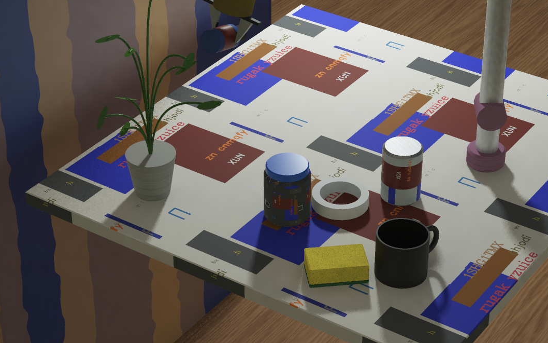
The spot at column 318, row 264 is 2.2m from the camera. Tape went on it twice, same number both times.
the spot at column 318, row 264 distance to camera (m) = 2.2
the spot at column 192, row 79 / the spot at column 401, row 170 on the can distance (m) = 0.56
